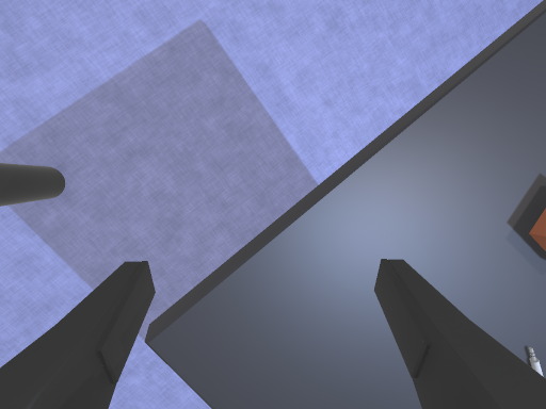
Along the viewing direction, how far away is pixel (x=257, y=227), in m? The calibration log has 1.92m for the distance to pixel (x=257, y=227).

1.92m, going by the figure you gave.

